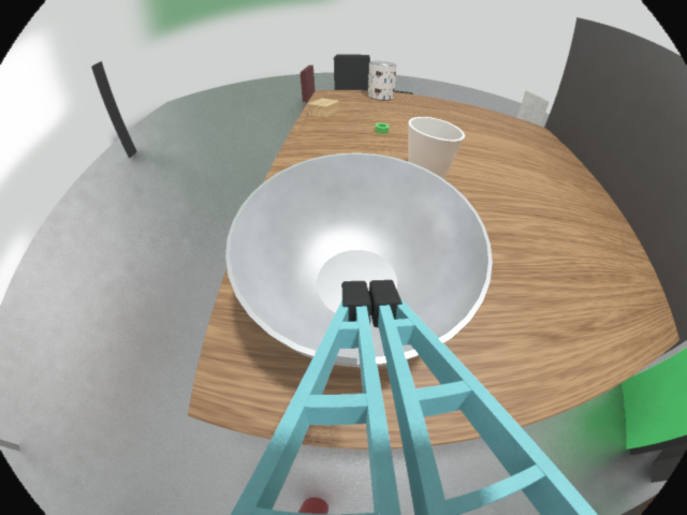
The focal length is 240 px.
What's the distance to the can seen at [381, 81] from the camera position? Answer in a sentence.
Measured from the camera, the can seen at [381, 81] is 52.7 cm away.
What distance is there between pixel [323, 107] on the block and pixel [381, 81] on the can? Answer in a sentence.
In the real scene, pixel [323, 107] on the block and pixel [381, 81] on the can are separated by 20.9 cm, point to point.
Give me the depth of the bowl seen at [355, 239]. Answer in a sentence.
The bowl seen at [355, 239] is at a depth of 26.2 cm.
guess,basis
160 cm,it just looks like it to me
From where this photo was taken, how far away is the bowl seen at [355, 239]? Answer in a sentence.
Measured from the camera, the bowl seen at [355, 239] is 26.2 cm away.
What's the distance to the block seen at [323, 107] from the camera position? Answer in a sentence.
The camera sees the block seen at [323, 107] at a depth of 46.9 cm.
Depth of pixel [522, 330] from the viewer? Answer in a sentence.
The z-distance from the camera to pixel [522, 330] is 19.9 cm.
